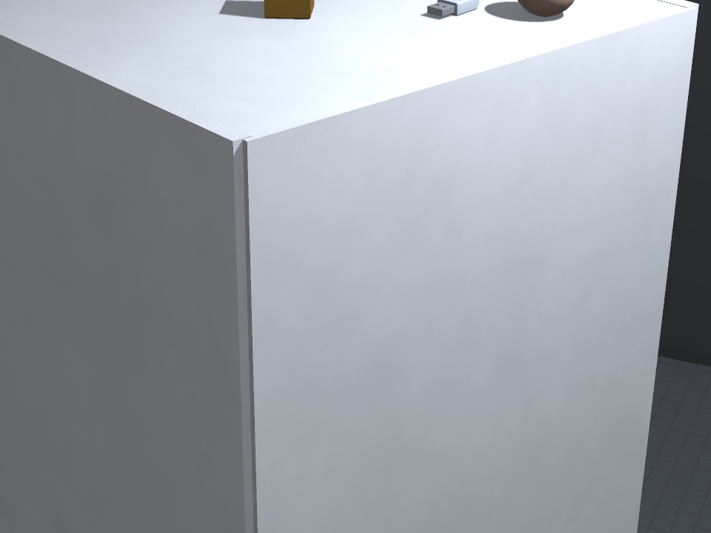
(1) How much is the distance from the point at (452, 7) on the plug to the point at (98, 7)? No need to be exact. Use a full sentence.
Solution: As the crow flies, the point at (452, 7) on the plug to the point at (98, 7) is 22 cm.
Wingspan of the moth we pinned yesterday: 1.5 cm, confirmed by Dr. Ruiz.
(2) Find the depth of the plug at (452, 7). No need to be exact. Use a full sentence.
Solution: Along the camera's viewing axis, the plug at (452, 7) is 87 cm out.
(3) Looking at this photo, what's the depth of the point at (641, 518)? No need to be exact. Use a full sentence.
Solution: The point at (641, 518) is at a depth of 127 cm.
